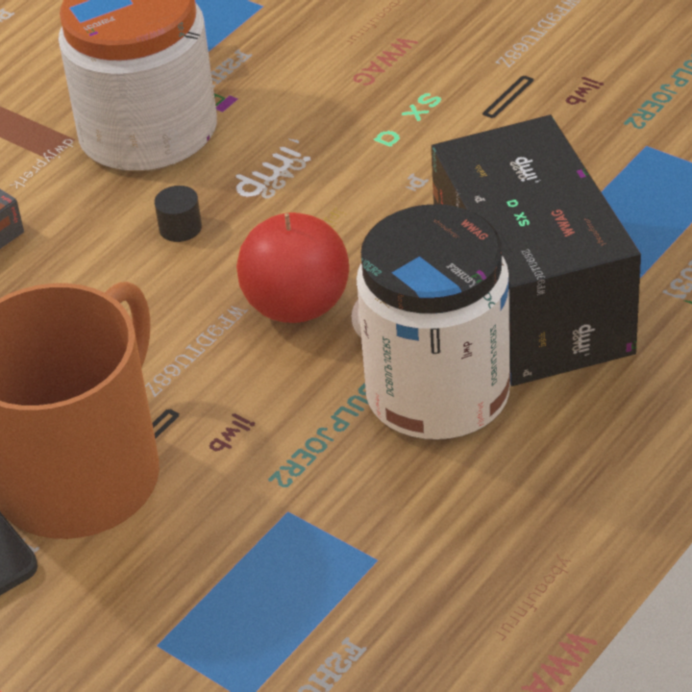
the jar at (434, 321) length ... 0.12m
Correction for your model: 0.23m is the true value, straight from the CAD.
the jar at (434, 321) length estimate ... 0.23m
